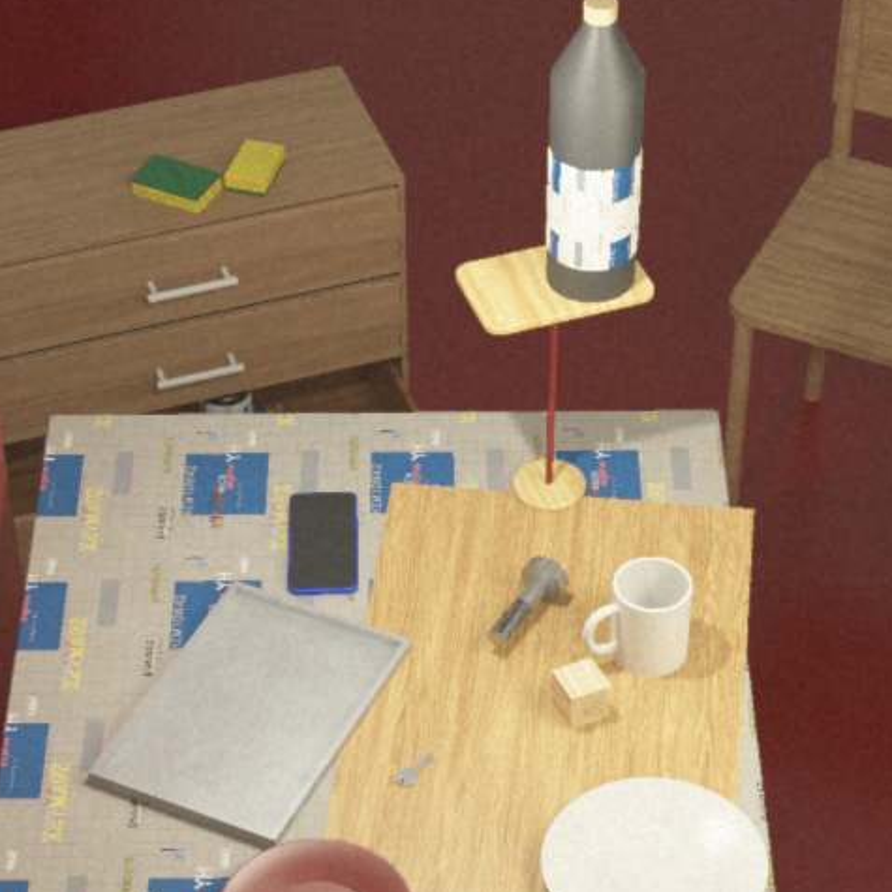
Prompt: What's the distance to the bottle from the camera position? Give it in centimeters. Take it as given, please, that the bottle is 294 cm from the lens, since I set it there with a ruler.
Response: 294

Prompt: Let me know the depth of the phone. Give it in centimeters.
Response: 324

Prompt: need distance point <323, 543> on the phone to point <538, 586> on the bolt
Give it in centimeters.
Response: 27

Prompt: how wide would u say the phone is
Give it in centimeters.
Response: 8

